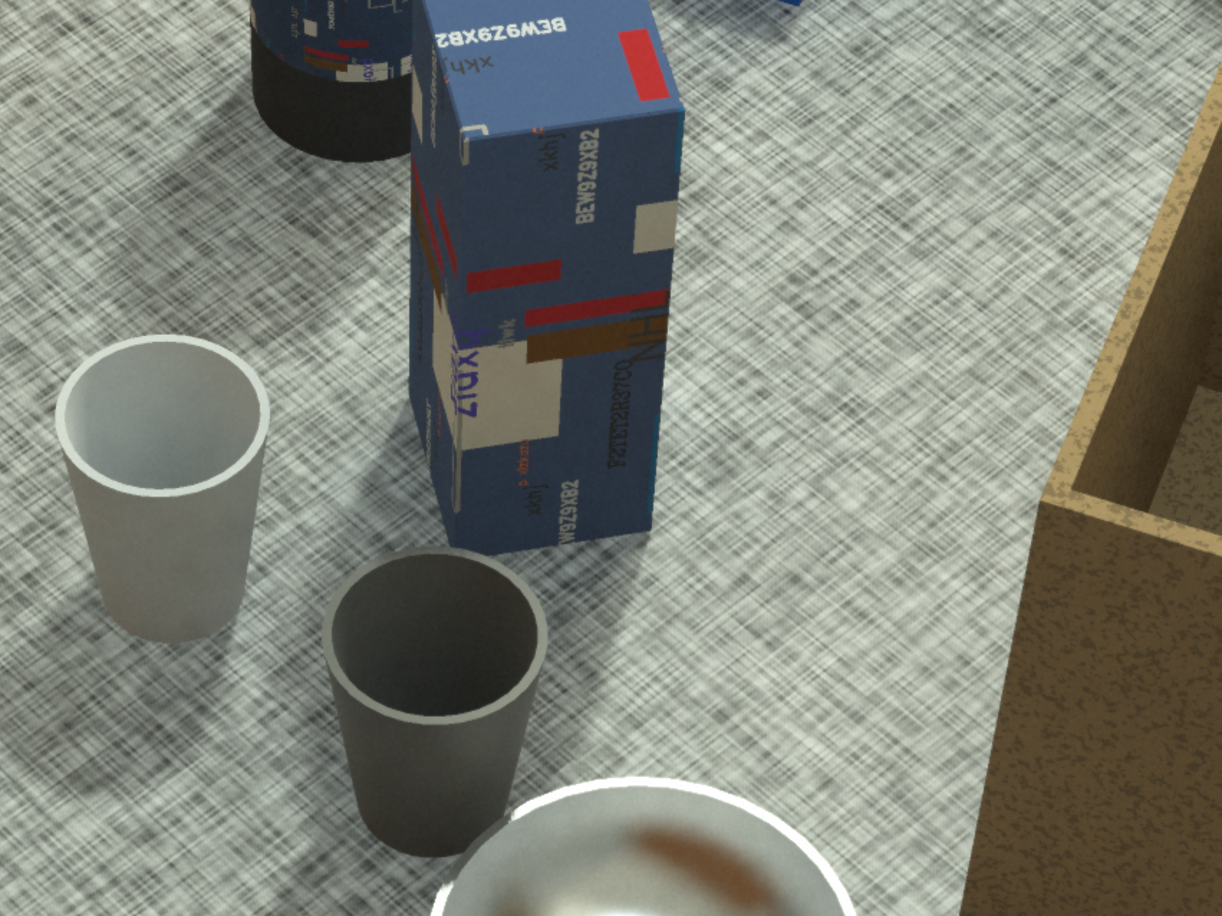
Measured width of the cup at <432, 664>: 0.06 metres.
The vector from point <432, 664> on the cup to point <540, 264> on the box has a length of 0.13 metres.
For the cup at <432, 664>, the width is 0.06 metres.
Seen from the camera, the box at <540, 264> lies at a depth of 1.26 metres.
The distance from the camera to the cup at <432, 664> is 1.3 metres.
